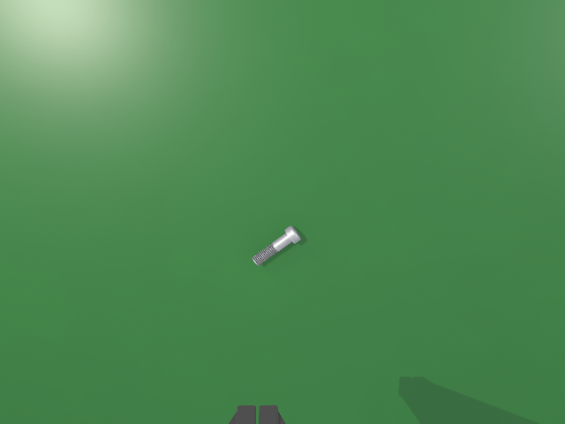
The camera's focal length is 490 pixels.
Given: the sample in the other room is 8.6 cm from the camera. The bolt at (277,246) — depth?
25.7 cm
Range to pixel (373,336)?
27.6 cm
